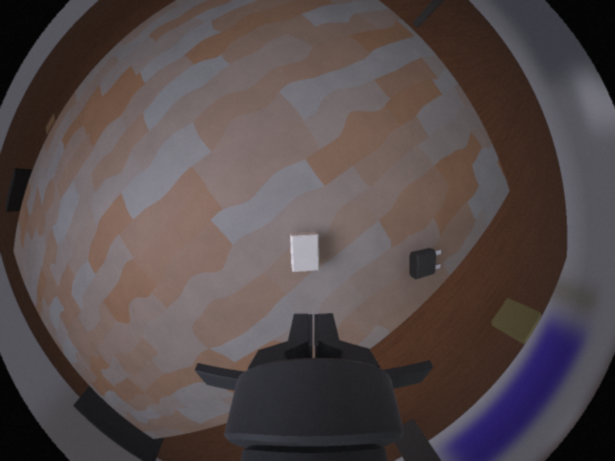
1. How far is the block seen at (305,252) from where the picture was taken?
9 in.
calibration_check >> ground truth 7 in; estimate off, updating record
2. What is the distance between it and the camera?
7 in.
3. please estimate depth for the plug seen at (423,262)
8 in.
